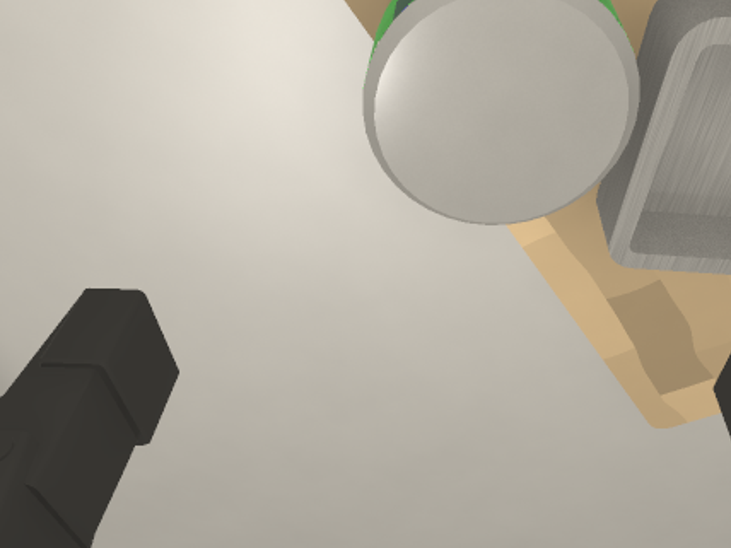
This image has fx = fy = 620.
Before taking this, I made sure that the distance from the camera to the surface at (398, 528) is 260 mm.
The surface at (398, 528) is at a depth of 260 mm.
